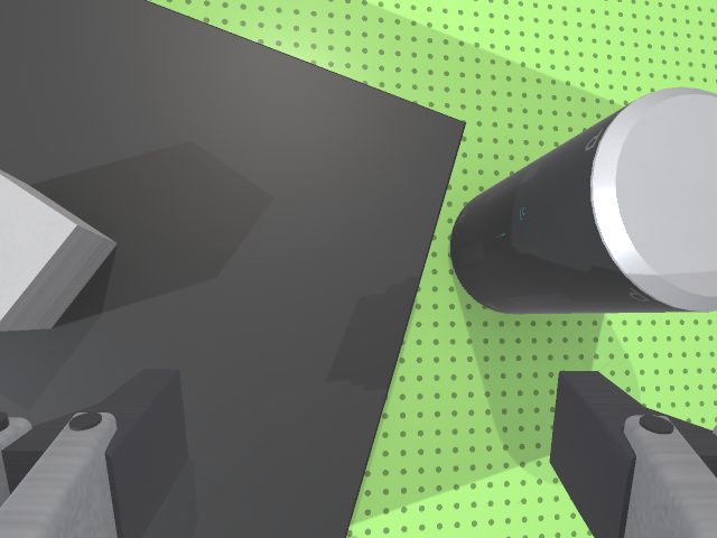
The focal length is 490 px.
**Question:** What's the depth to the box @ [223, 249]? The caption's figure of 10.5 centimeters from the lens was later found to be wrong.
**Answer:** Around 13.9 centimeters.

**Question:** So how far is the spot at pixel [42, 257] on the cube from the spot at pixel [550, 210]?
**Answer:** Around 14 centimeters.

